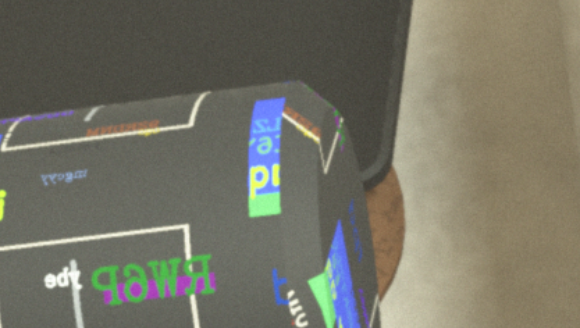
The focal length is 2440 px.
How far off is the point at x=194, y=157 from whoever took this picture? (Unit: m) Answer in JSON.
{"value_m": 0.457}

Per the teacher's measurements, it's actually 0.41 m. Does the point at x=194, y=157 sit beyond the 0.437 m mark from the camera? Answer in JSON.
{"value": false}

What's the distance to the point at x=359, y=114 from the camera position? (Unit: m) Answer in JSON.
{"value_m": 0.544}

